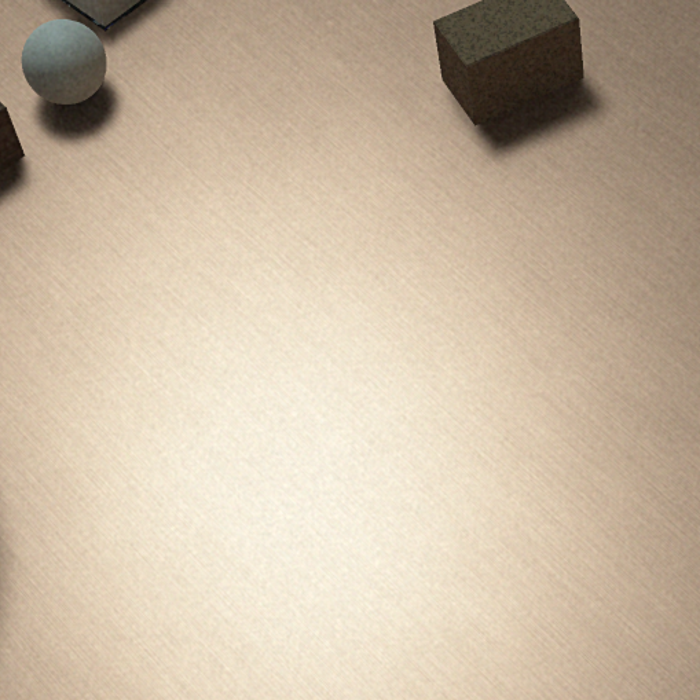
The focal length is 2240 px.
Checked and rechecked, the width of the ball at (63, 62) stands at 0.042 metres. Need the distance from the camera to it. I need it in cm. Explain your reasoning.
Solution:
True size ≈ 4.2 cm (your figure)
Edge pixels: (22, 61), (106, 61)
Size in pixels = 106 - 22 = 84 px
Depth = focal length × true size / size in pixels = 2240 × 4.2 / 84 = 112.0 cm
